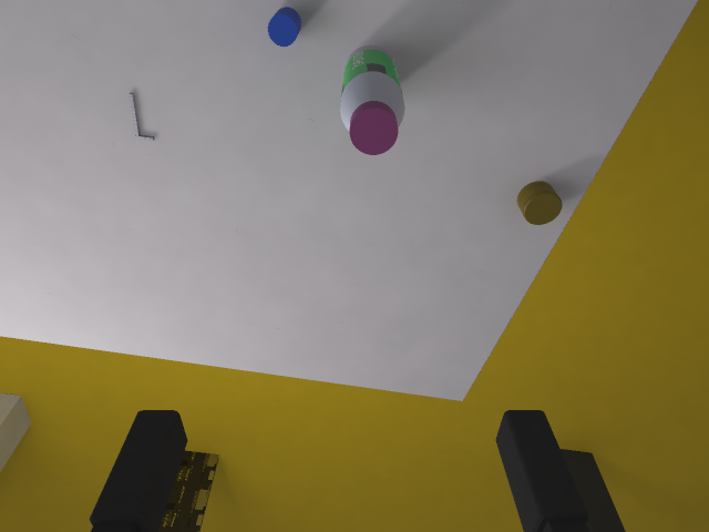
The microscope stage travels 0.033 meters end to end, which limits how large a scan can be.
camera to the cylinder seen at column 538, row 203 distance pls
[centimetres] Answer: 43cm
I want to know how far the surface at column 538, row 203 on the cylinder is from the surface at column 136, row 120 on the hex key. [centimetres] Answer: 37.5cm
